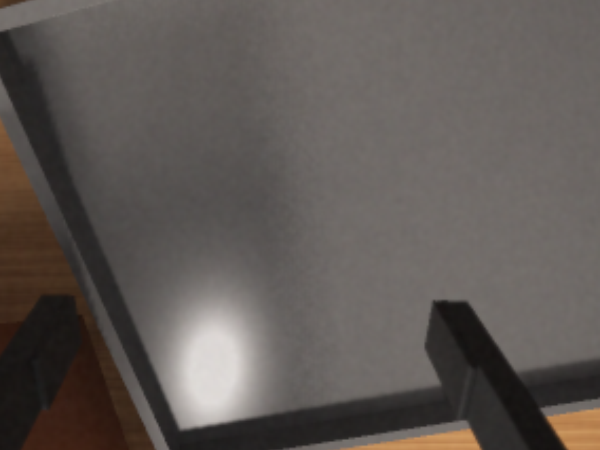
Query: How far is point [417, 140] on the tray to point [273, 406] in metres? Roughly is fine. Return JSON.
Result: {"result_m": 0.13}
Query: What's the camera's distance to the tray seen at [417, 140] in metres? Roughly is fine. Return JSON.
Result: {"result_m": 0.16}
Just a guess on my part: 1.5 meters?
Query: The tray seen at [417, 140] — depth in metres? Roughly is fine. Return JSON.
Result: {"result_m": 0.16}
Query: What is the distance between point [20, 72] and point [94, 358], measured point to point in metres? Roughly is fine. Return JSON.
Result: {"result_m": 0.12}
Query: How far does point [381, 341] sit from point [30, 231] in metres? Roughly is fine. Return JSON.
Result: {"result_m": 0.14}
